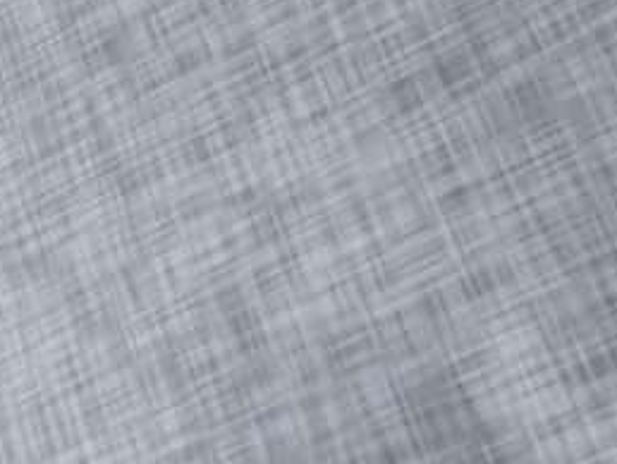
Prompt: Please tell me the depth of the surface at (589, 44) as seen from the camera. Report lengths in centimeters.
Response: 40.7cm

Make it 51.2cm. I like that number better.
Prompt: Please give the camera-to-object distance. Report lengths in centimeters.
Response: 40.7cm

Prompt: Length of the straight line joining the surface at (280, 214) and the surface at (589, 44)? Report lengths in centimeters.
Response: 15.3cm

